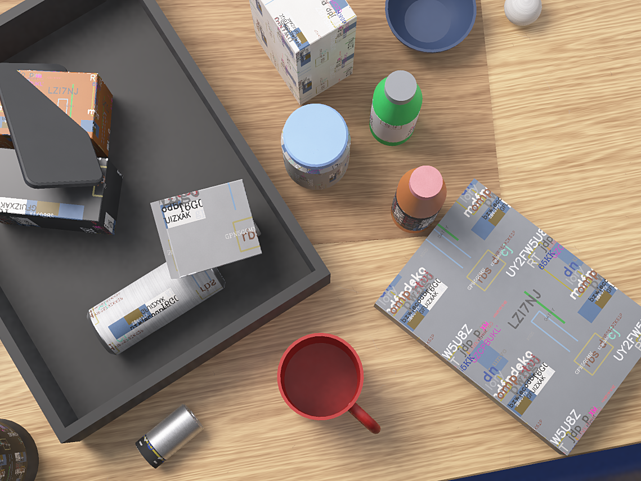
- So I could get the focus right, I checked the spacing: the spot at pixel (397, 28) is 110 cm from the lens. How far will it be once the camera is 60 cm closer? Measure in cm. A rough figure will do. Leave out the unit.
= 50
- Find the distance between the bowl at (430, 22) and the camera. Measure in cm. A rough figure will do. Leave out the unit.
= 111
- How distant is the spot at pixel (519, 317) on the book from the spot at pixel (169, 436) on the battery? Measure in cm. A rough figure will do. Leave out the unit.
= 37
